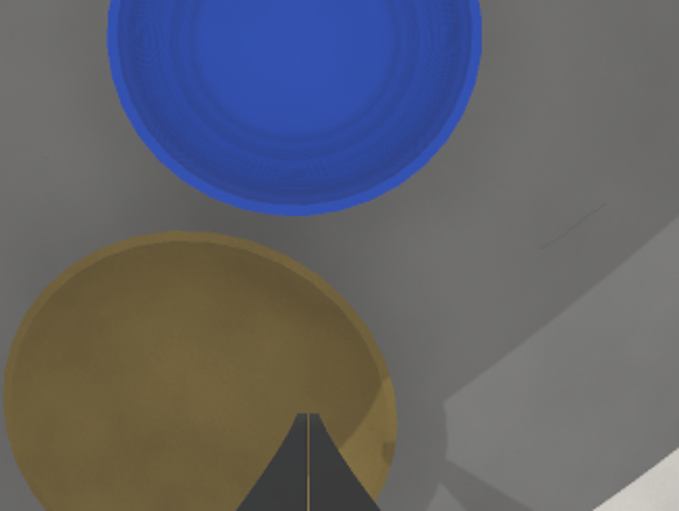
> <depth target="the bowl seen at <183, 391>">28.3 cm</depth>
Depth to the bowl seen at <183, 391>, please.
28.3 cm
